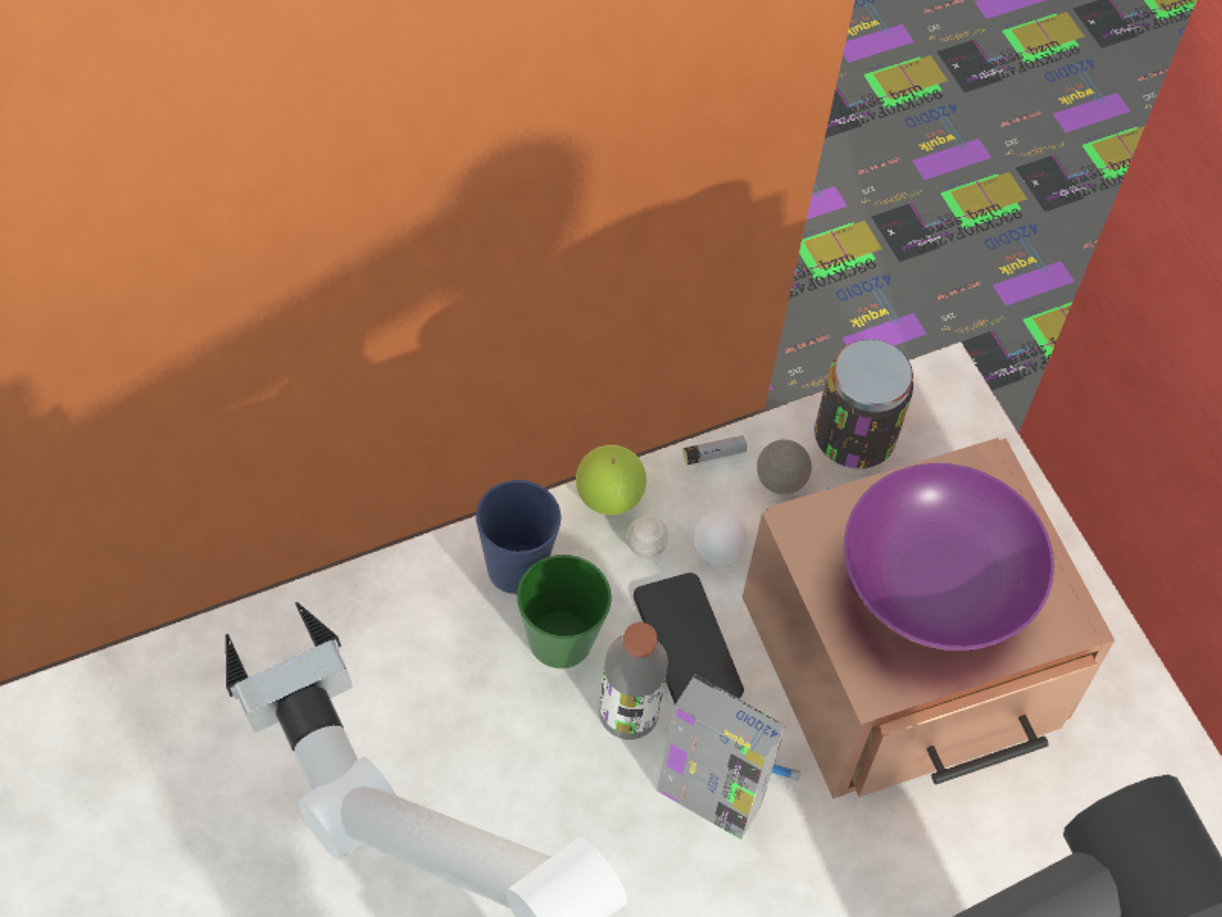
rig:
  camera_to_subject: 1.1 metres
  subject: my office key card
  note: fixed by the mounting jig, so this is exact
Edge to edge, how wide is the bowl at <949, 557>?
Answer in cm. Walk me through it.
Distance from the camera ~ 200.6 cm
Edge pixels: (845, 557), (1053, 557)
Span in the image = 1053 - 845 = 208 px
Focal length ~ 2190 px
Physical span = distance from the camera * span in the image / focal length = 200.6 * 208 / 2190 = 19.1 cm
